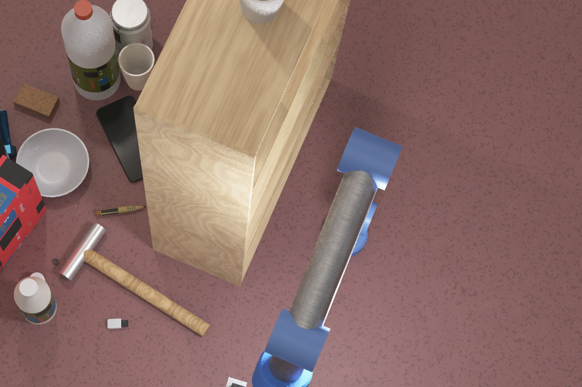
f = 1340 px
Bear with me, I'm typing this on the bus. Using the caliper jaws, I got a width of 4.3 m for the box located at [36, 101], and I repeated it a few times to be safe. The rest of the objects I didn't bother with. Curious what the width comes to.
That 4.3 m doesn't fit this picture. I'd estimate 0.05 m.

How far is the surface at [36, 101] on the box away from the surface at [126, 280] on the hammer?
I'd say 0.38 m.

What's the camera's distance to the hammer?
I'd say 2.37 m.

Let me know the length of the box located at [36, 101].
around 0.08 m

